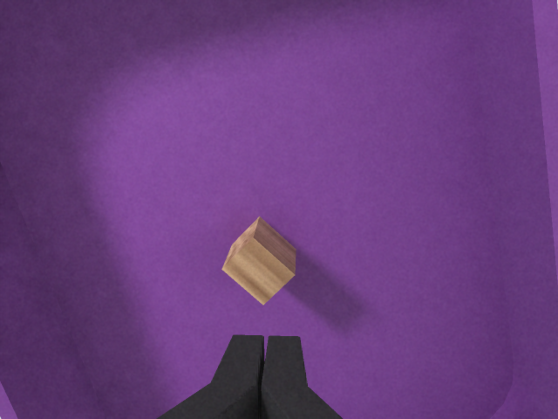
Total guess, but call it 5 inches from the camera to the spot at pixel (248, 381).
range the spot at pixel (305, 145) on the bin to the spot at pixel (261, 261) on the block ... 2.1 inches
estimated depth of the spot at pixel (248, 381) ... 4 inches
